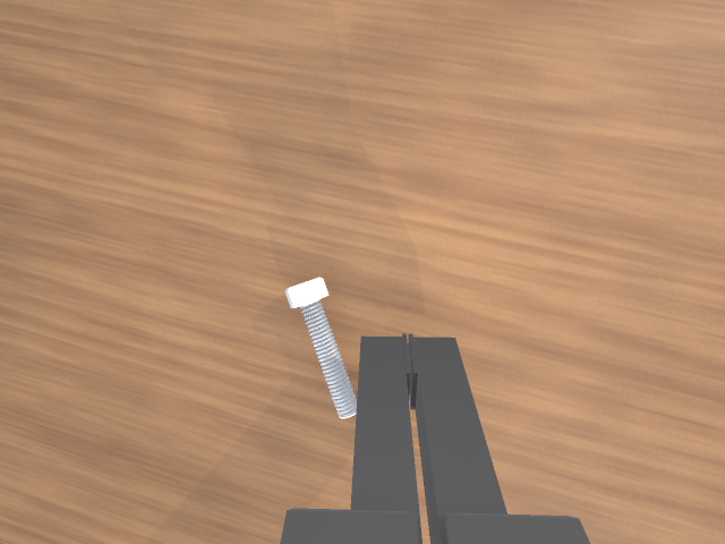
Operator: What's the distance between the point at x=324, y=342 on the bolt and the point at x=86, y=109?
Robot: approx. 12.6 cm
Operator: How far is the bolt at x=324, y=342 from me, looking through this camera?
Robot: approx. 12.8 cm
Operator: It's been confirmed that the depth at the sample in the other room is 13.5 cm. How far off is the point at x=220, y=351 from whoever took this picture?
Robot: approx. 14.5 cm
